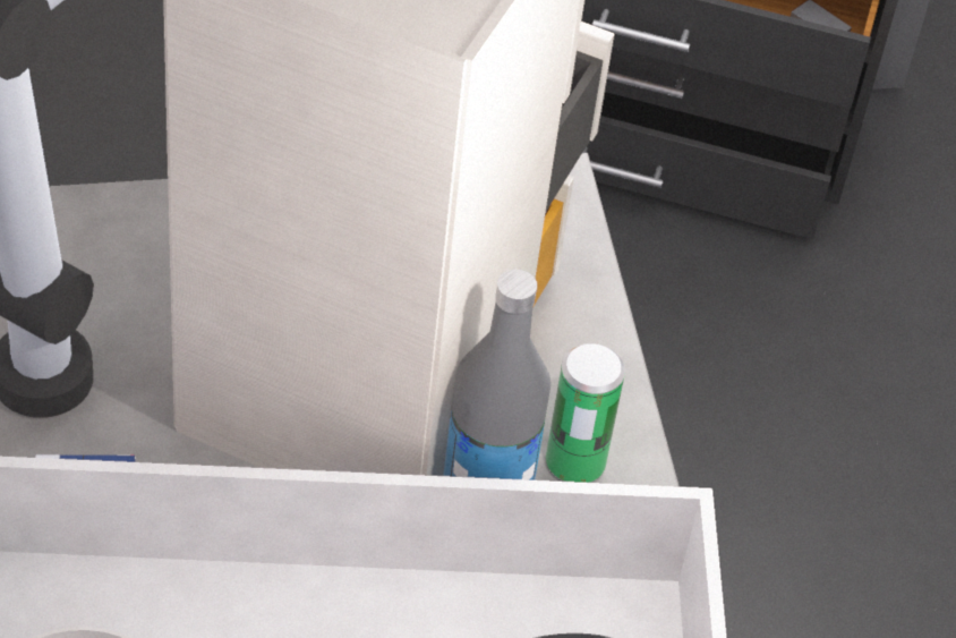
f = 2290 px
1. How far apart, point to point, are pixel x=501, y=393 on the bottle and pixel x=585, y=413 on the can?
Approx. 15 centimeters
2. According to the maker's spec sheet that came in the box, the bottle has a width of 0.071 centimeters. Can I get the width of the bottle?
Roughly 7 centimeters. The 0.071 centimeters figure must have the wrong number or unit.
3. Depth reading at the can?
Approx. 190 centimeters
